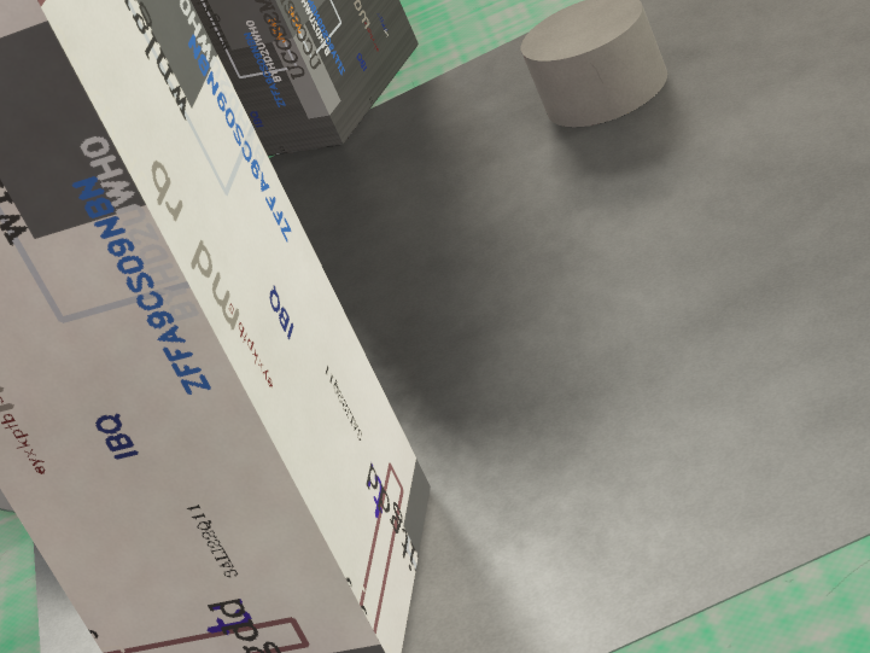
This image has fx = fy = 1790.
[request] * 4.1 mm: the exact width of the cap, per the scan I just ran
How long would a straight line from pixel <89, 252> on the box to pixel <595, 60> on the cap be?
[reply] Roughly 26.6 cm
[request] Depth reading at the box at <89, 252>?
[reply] Roughly 35.9 cm
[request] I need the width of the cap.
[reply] That 4.1 mm doesn't fit this picture. I'd estimate 4.1 cm.
